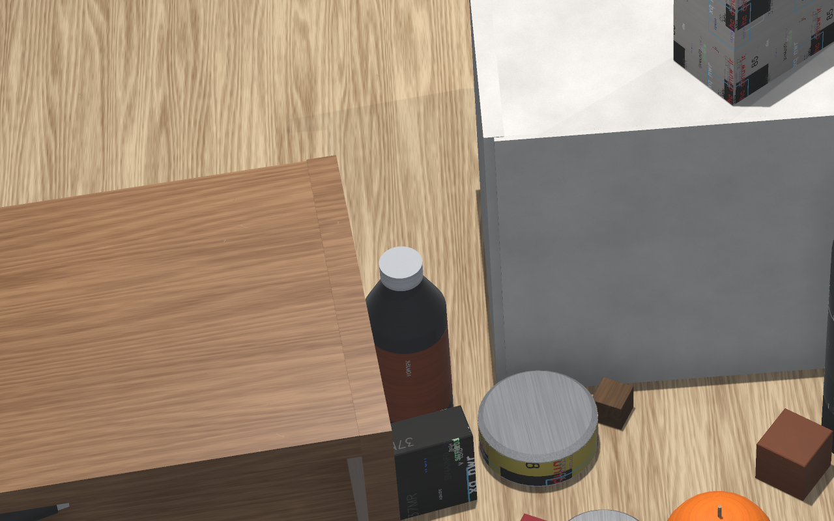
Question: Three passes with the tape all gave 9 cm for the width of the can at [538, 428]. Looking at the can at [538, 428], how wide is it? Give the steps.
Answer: Real size: about 9.0 cm (as stated)
Answer: 9.0 cm
